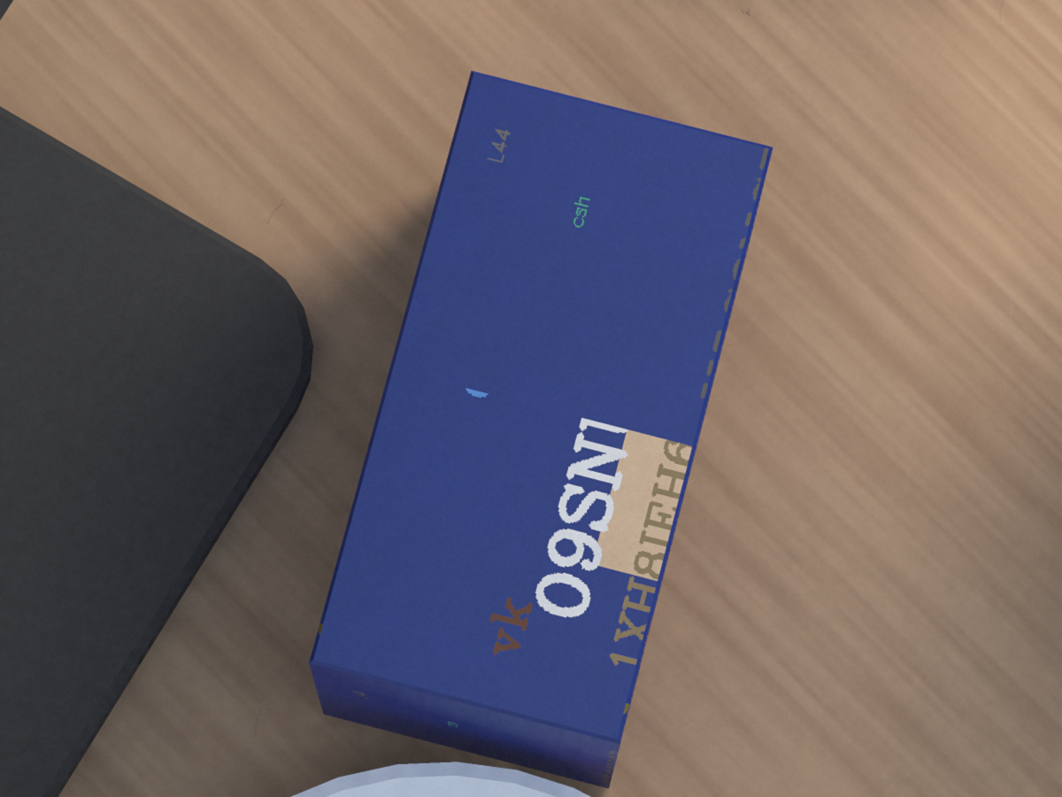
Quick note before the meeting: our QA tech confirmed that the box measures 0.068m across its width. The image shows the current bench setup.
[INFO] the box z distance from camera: 0.915m
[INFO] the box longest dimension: 0.152m
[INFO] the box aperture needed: 0.068m
